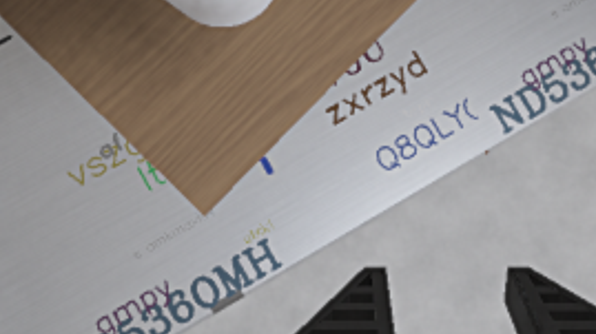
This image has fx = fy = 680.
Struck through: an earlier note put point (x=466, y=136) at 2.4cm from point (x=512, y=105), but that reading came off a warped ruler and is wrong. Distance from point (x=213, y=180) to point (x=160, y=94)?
Roughly 5.5cm
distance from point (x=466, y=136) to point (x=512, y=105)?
Roughly 3.1cm
